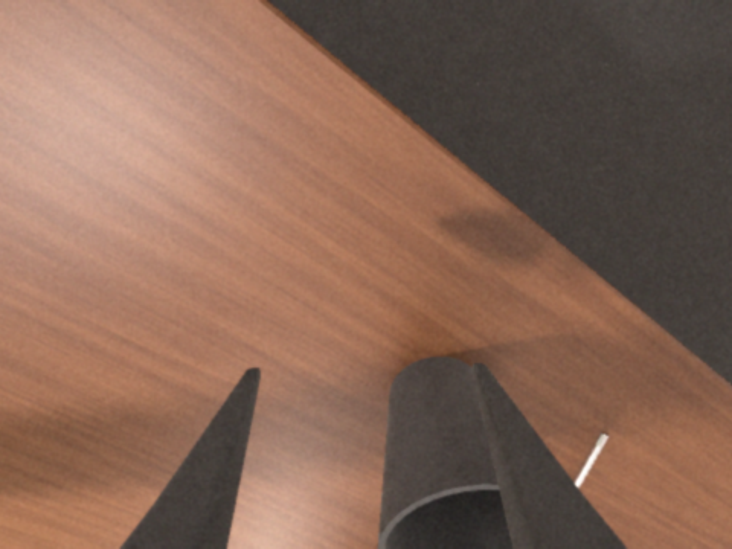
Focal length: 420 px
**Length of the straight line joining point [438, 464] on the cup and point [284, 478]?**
Between point [438, 464] on the cup and point [284, 478], the distance is 16.7 cm.

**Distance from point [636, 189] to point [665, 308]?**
The straight-line distance between point [665, 308] and point [636, 189] is 34.6 cm.

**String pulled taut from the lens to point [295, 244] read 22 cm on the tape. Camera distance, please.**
The distance between the lens and point [295, 244] is 22 cm.

